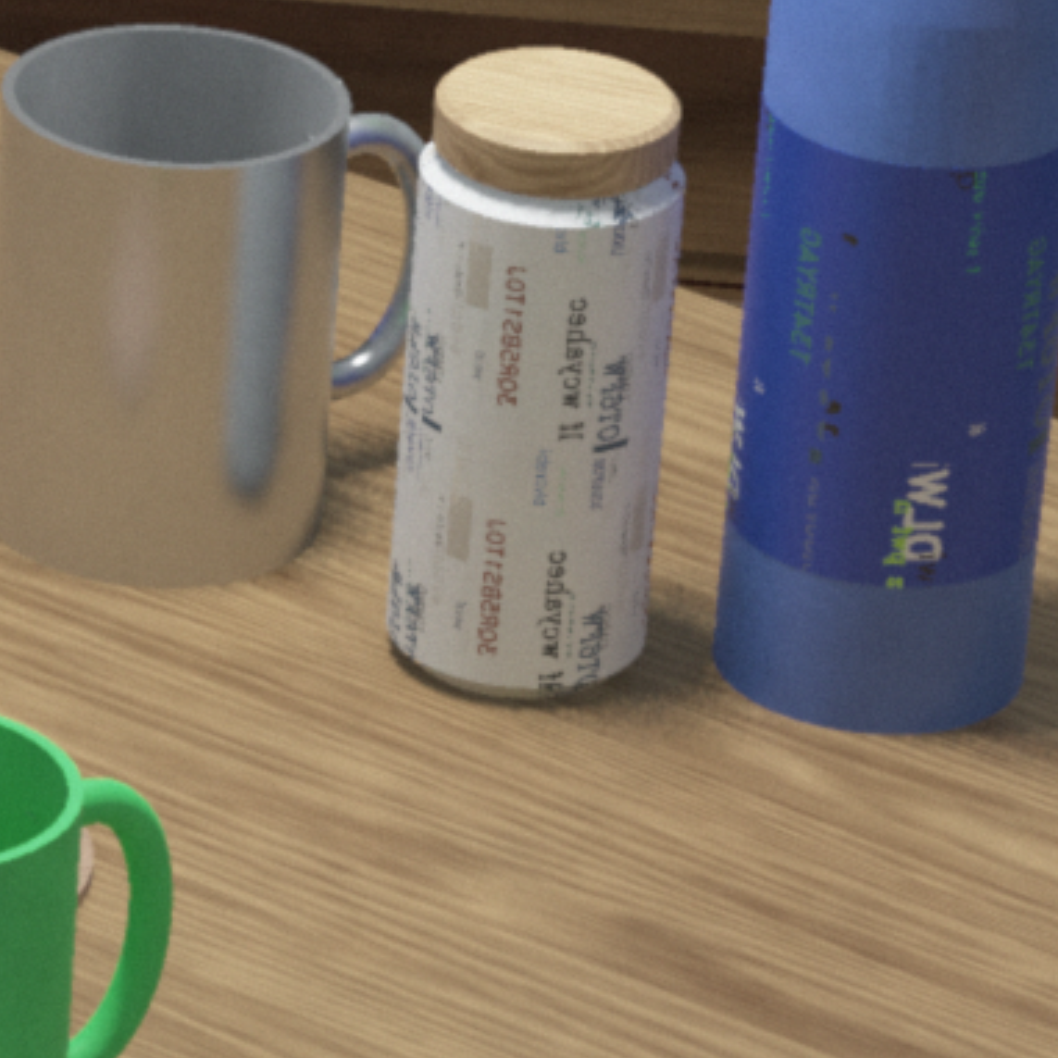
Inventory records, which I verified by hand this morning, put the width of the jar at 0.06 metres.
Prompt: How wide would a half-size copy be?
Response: It works out to 0.03 metres.

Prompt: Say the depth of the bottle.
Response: The depth is 2.19 metres.

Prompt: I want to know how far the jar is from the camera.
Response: It's 2.22 metres away.

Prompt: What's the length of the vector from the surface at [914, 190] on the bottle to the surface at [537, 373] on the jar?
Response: 0.1 metres

